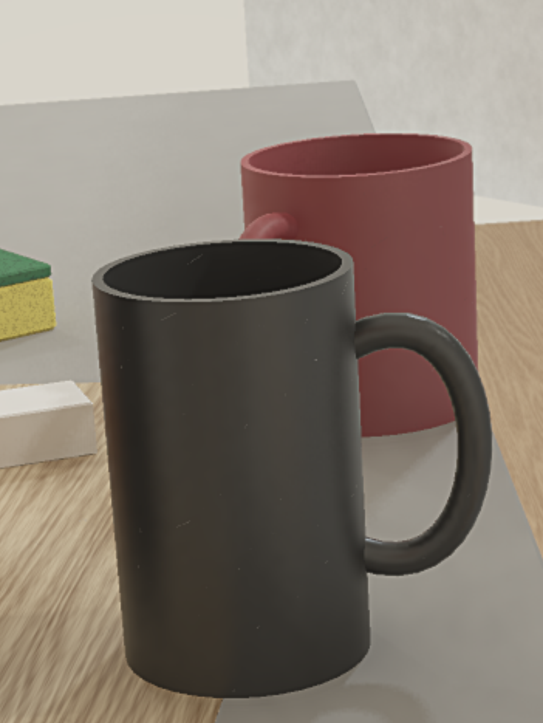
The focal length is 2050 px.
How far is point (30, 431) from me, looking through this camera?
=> about 77.4 cm
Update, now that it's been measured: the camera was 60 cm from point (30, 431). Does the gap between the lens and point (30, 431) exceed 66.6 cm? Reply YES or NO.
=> NO
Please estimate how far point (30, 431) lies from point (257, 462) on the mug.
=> about 18.6 cm
